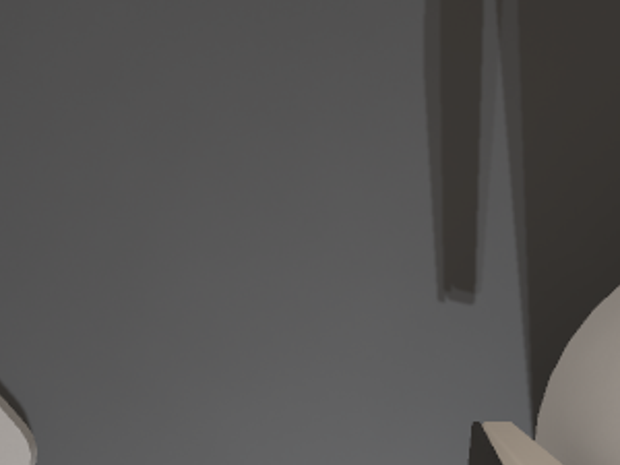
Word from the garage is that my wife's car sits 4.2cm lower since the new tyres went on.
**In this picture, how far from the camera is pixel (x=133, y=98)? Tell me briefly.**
The camera is 13.8cm from pixel (x=133, y=98).

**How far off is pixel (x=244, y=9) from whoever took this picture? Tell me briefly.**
Estimated at 13.5cm.

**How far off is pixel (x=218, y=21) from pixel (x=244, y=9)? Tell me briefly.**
Close to 0.6cm.

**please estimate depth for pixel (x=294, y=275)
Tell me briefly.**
Approximately 13.9cm.

